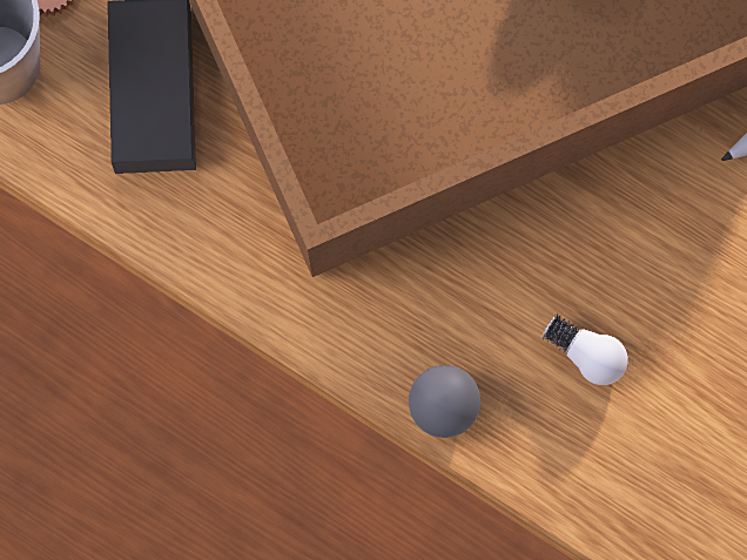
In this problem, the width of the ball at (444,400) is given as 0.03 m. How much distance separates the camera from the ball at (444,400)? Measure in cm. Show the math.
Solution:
Actual span = 3.0 cm (as stated)
Endpoints: (409, 401), (479, 401)
Span in the image = 479 − 409 = 70 px
Focal length ≈ 3430 px
Distance = focal length × actual span ÷ span in the image = 3430 × 3.0 ÷ 70 = 147.0 cm
